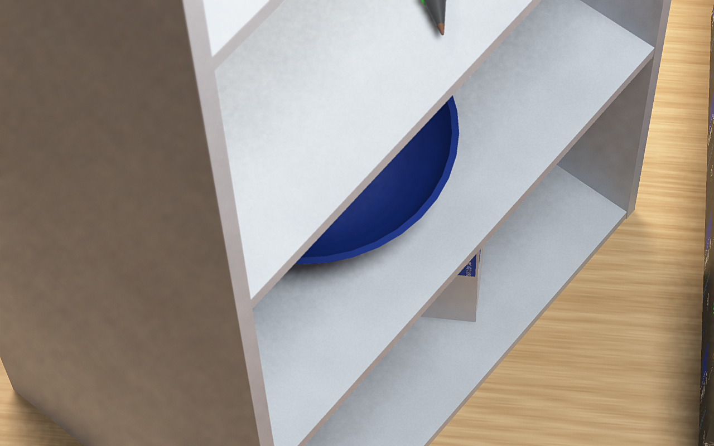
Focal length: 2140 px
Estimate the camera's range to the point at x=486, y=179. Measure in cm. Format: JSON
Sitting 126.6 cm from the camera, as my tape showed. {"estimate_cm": 126.6}
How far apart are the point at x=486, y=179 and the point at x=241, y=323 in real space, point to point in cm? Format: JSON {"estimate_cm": 30.1}
